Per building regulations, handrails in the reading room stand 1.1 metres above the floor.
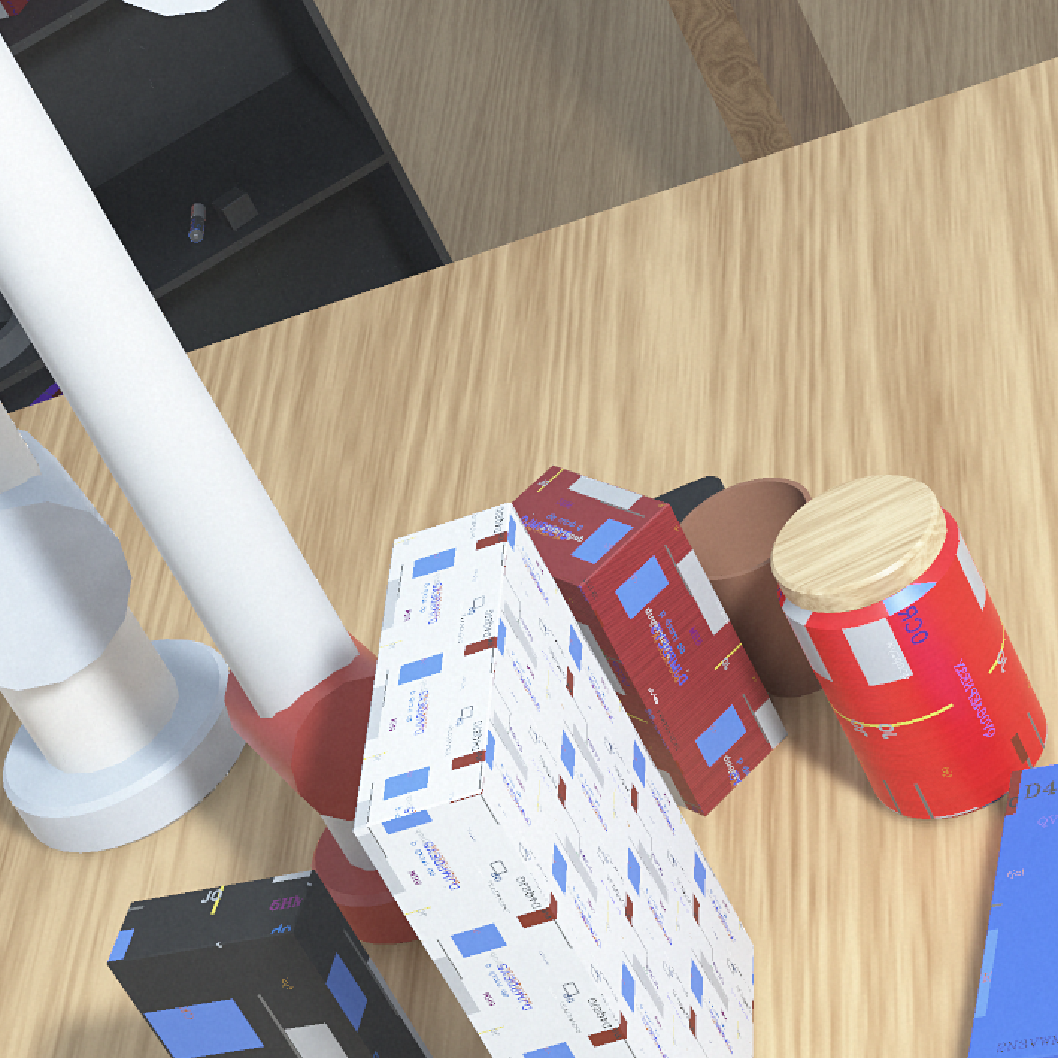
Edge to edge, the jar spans 0.09 metres.
